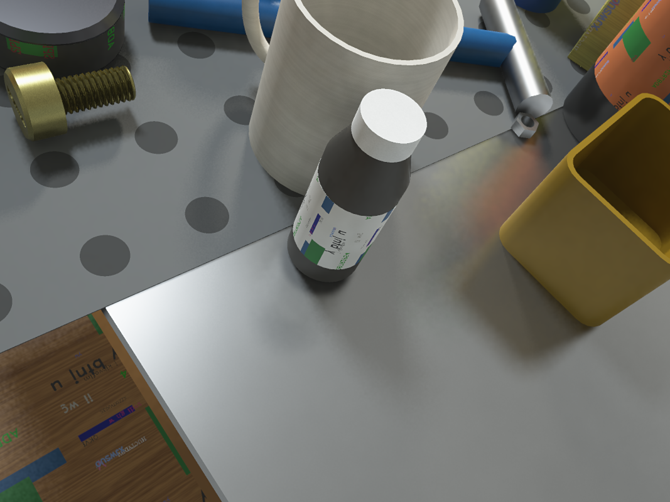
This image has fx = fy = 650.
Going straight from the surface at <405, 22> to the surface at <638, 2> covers 21.7 cm.
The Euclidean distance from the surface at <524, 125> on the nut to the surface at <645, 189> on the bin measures 9.5 cm.
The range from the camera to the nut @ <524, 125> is 47.1 cm.
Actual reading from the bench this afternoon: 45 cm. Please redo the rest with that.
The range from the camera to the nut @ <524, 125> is 45 cm.
